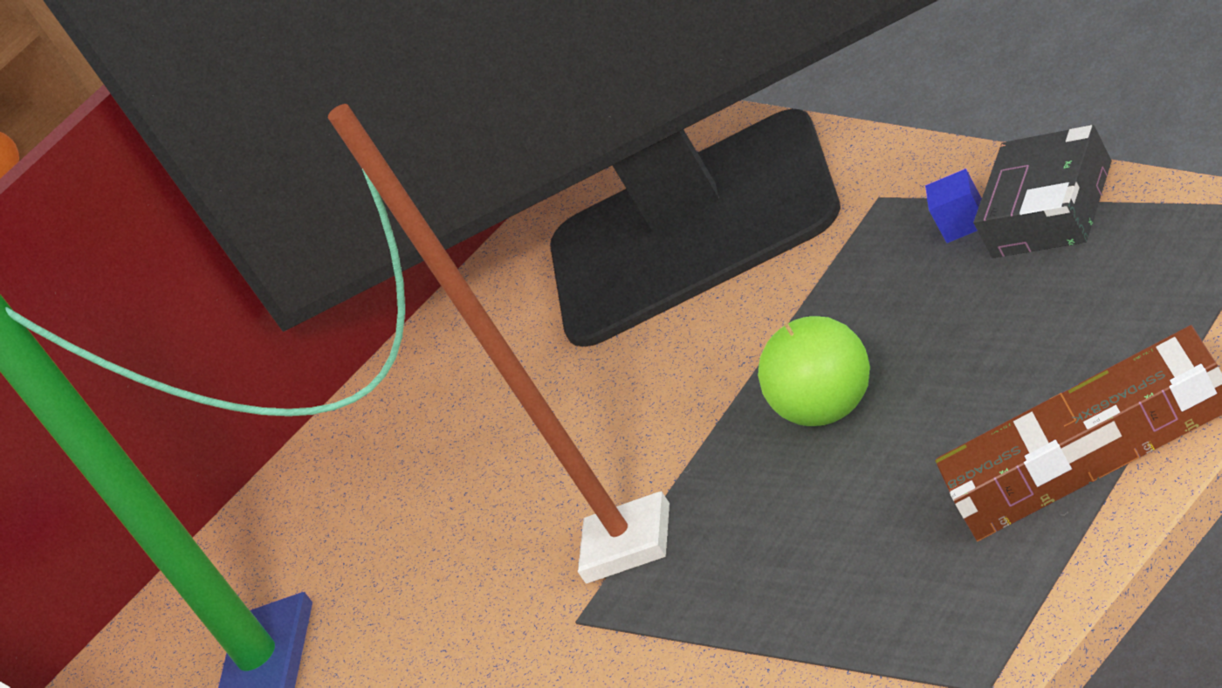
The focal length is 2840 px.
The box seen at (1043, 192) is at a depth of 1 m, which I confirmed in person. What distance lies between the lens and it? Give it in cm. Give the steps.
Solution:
Depth ≈ 100.0 cm (given)
There's nothing to calculate: the depth is 100.0 cm.
